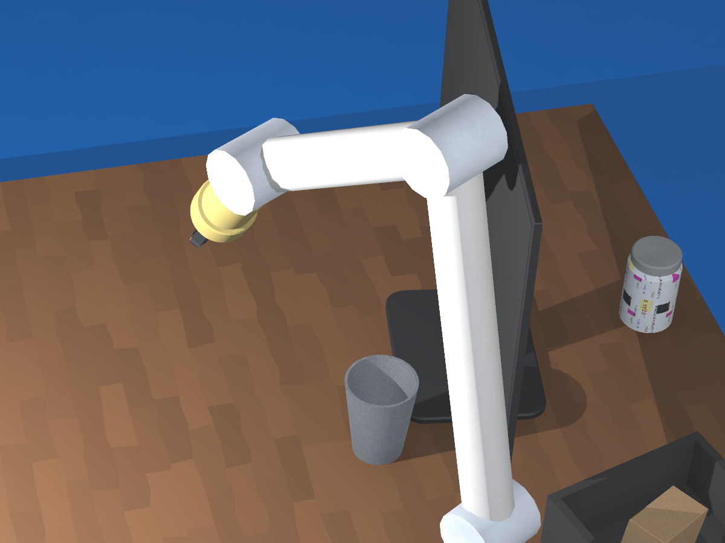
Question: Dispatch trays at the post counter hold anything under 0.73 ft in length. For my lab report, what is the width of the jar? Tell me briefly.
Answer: The jar: about 0.2 ft.

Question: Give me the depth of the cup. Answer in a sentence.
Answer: That's 7.2 ft.

